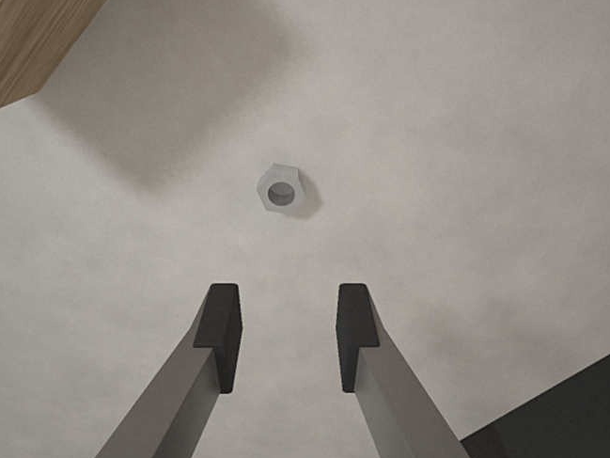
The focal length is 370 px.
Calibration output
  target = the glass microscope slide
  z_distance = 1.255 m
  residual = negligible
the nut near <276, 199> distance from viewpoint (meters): 0.229
